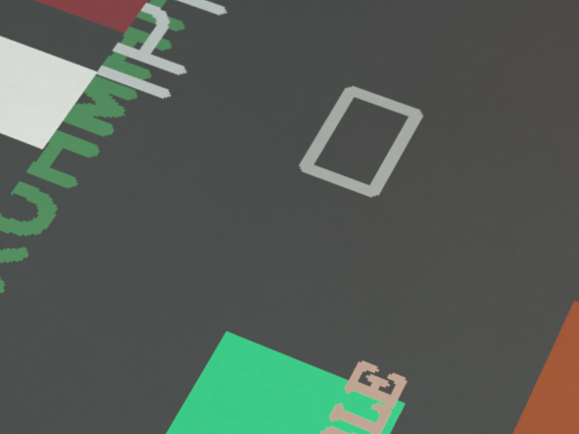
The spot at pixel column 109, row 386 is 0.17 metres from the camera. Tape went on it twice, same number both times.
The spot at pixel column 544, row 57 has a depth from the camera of 0.19 metres.
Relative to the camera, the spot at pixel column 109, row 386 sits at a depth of 0.17 metres.
